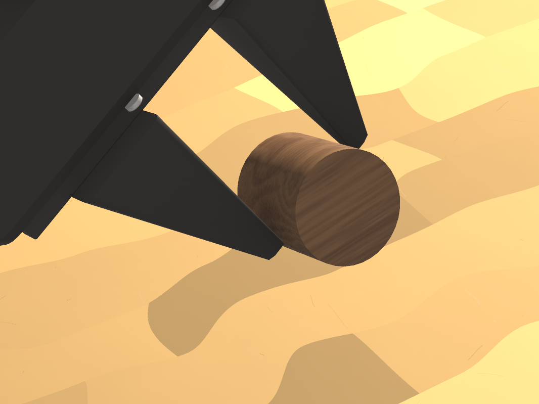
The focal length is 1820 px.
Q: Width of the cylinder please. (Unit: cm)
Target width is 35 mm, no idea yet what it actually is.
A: Approx. 3.1 cm
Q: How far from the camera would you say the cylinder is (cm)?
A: Approx. 47.9 cm
